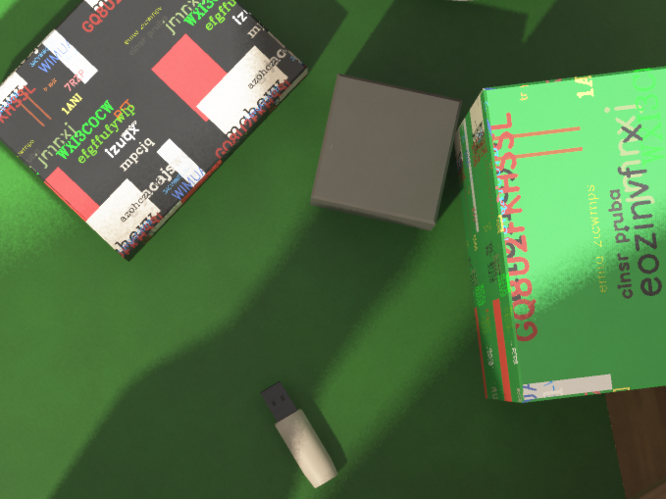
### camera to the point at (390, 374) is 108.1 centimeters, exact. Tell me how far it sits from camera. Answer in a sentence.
That's 108.1 centimeters.

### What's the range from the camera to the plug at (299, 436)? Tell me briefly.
106.9 centimeters.

